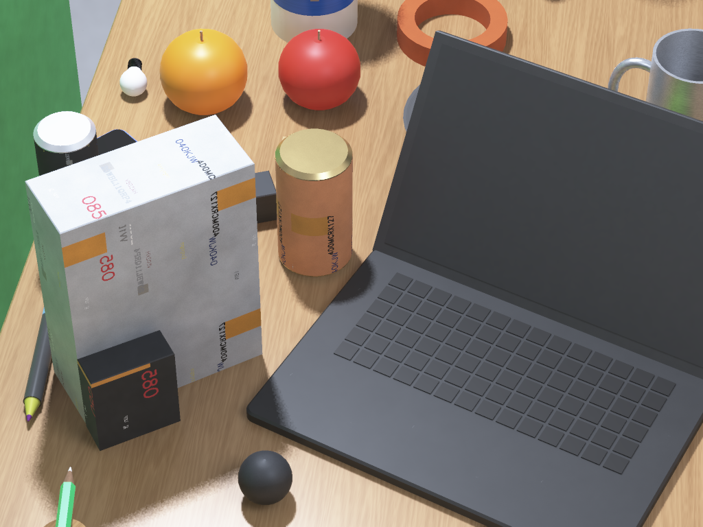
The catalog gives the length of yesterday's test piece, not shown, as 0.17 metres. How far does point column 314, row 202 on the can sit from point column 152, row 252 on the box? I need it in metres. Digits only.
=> 0.2
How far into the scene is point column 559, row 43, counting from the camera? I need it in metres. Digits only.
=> 1.96
